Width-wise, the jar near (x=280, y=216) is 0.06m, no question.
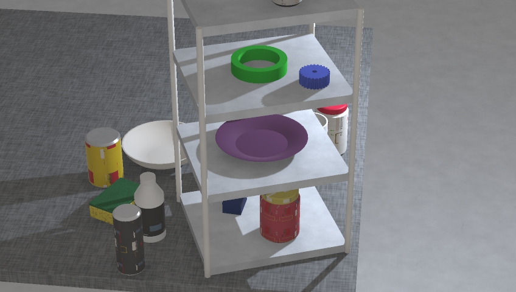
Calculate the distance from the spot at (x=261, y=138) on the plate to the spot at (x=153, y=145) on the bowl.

Straight line: 0.32m.

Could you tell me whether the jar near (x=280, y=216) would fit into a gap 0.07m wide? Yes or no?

yes

